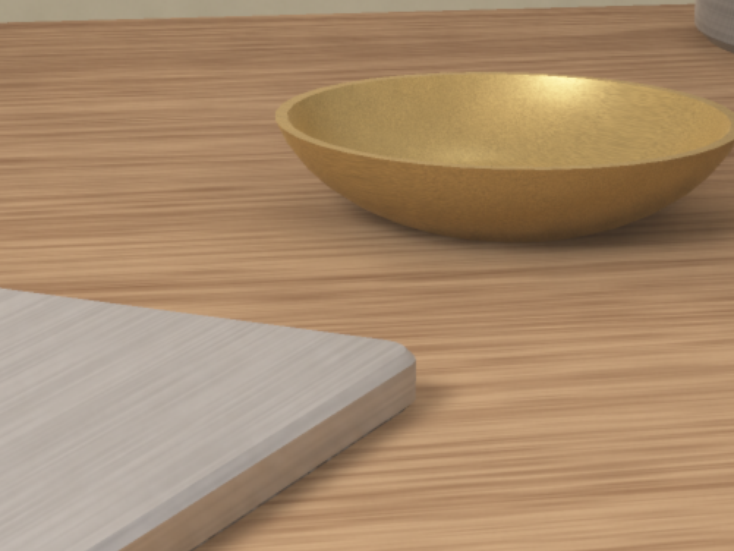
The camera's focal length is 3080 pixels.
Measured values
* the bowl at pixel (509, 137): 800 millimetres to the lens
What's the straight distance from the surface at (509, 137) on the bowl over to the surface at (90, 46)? 215 millimetres.
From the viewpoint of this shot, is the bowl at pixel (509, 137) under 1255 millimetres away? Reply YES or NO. YES.
